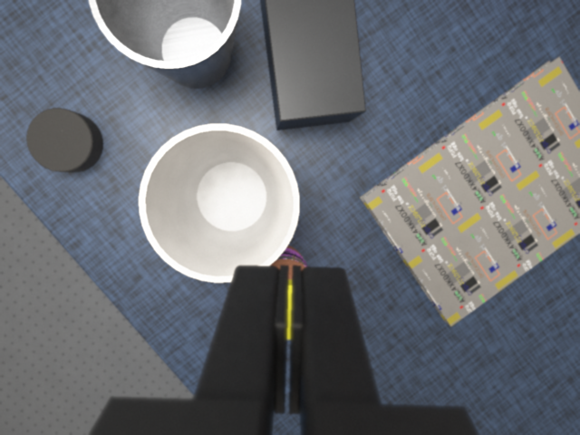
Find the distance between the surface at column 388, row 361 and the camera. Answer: About 32.7 centimeters
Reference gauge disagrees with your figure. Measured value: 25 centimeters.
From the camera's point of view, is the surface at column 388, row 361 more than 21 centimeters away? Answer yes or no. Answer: Yes
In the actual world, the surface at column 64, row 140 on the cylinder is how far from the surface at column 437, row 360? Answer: About 25.4 centimeters
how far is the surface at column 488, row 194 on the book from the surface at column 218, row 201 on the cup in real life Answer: About 16.1 centimeters
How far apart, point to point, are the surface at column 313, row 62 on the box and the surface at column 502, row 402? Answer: About 24.5 centimeters
